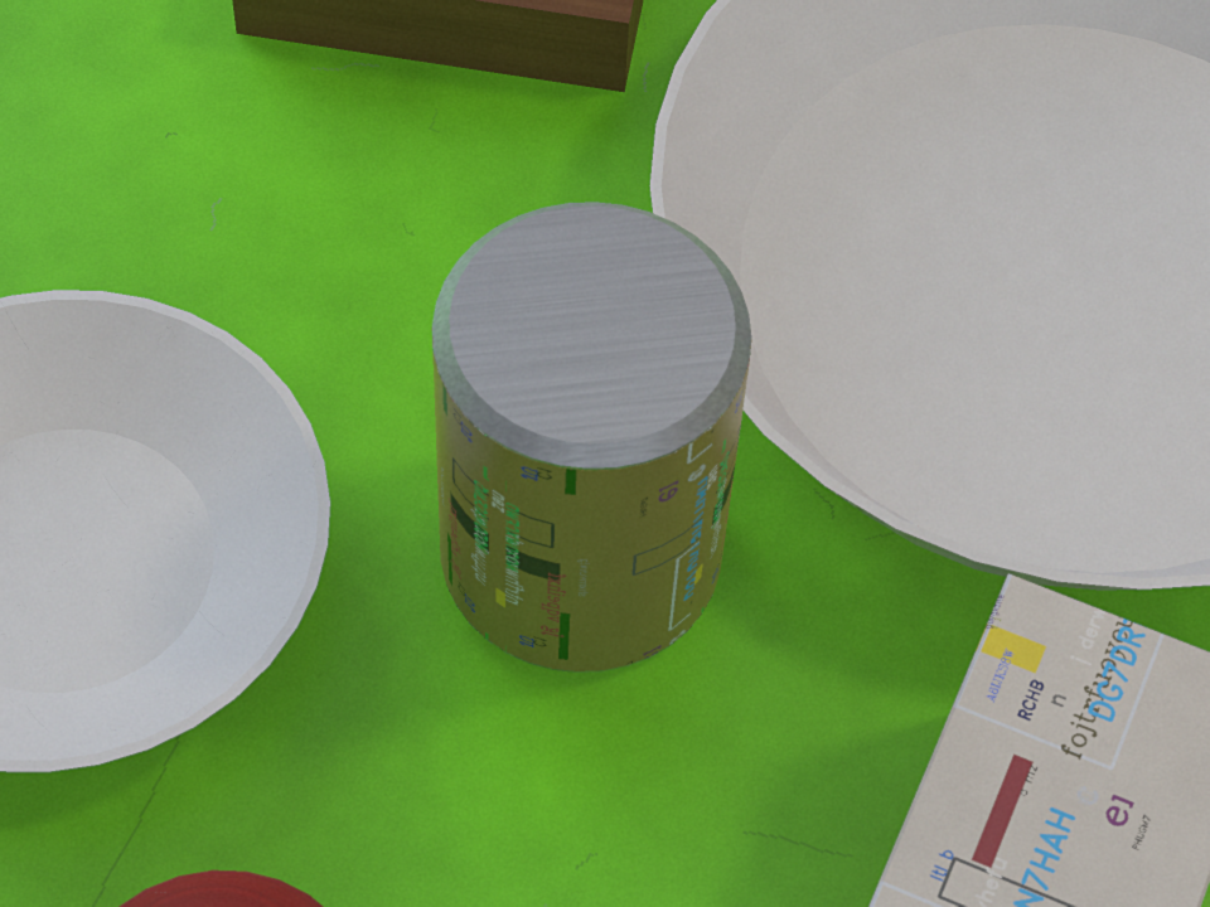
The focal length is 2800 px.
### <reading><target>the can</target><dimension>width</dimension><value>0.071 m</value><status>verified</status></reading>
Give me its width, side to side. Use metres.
0.071 m.

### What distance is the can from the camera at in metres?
0.629 m.

